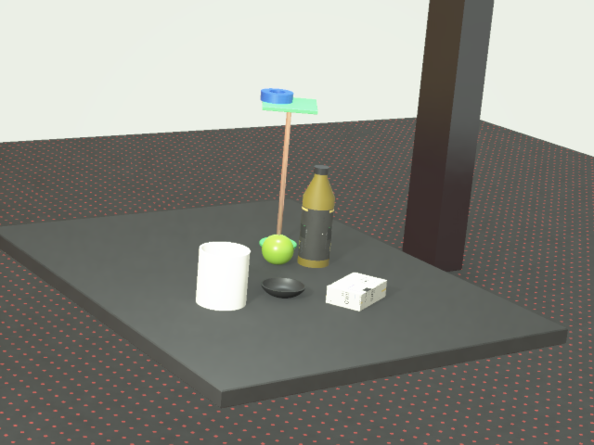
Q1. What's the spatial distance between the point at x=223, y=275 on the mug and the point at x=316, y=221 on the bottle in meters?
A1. 0.34 metres.

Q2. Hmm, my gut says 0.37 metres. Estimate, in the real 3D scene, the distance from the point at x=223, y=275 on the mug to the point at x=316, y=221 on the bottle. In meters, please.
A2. 0.34 metres.

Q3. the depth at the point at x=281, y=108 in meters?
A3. 2.77 metres.

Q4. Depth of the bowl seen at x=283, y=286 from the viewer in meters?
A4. 2.64 metres.

